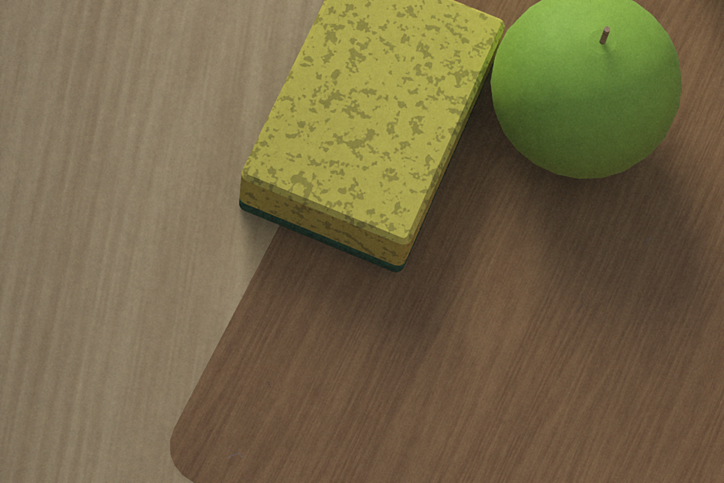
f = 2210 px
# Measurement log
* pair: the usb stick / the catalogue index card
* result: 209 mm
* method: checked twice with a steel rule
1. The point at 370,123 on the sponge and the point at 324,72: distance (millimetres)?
around 29 mm
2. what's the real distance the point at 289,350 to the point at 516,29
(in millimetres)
around 159 mm
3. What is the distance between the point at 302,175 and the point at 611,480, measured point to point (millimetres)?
around 173 mm
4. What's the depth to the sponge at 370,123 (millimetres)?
around 896 mm
